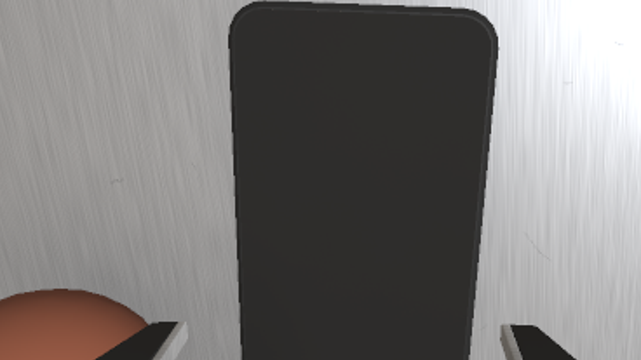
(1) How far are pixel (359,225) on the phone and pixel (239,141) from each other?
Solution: 3.9 centimeters
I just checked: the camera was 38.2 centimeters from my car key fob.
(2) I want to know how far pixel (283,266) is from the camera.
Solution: 15.7 centimeters
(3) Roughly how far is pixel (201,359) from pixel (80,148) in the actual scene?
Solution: 7.5 centimeters
